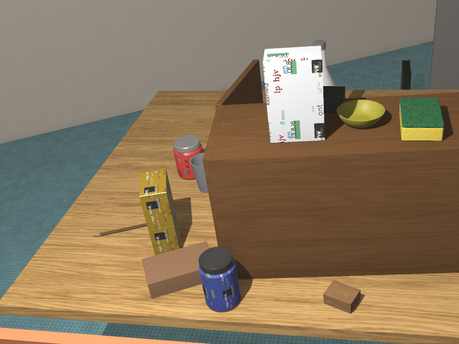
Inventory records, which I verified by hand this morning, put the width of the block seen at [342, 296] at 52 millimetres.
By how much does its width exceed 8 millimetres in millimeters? 44 millimetres
